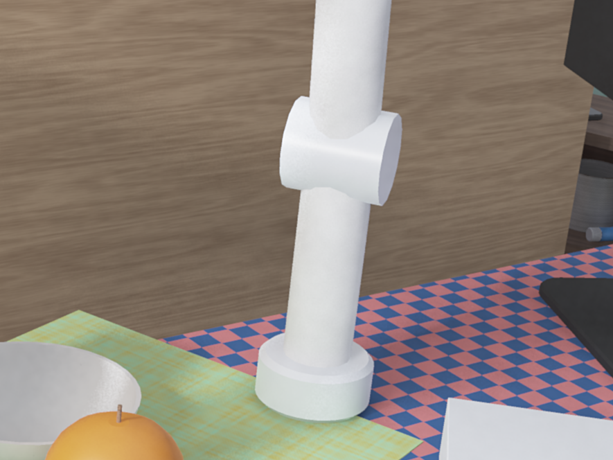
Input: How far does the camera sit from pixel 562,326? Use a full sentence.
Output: The distance between the lens and pixel 562,326 is 124.4 cm.
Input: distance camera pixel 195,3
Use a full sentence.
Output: The depth of pixel 195,3 is 147 cm.
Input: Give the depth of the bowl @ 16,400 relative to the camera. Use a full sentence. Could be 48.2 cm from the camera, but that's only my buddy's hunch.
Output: The bowl @ 16,400 has a depth from the camera of 100.3 cm.
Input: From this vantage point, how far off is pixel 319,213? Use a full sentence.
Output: The distance between the lens and pixel 319,213 is 100.5 cm.
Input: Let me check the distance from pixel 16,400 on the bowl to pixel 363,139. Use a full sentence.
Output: A string stretched from pixel 16,400 on the bowl to pixel 363,139 would measure 27.9 cm.
